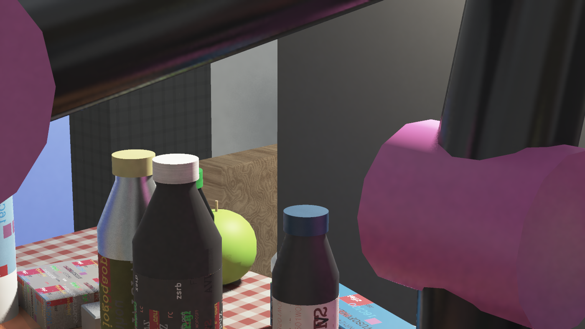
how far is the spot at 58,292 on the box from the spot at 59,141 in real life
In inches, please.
14.3
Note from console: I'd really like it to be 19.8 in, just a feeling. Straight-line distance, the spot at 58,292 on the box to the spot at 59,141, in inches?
14.3
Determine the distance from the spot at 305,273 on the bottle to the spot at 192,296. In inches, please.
3
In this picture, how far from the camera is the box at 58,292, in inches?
35.2
